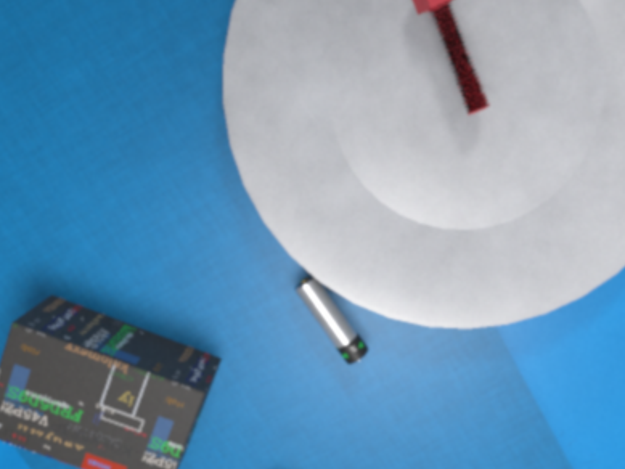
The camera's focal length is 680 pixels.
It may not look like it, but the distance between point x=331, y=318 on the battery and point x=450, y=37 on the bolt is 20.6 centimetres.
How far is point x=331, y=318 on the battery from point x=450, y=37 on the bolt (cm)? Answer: 20.6cm
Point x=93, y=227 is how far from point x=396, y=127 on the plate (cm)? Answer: 22.6cm
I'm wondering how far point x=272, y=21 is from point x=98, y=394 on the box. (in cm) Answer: 27cm
